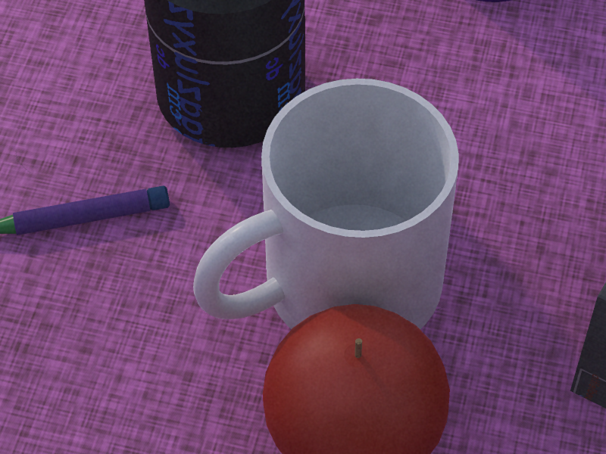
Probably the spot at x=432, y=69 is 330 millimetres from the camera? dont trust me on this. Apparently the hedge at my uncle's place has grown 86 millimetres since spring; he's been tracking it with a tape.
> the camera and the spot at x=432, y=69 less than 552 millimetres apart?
No.
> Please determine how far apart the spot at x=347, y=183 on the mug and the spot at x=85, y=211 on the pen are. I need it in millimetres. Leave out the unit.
113
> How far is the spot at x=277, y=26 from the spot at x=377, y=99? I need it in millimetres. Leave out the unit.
56
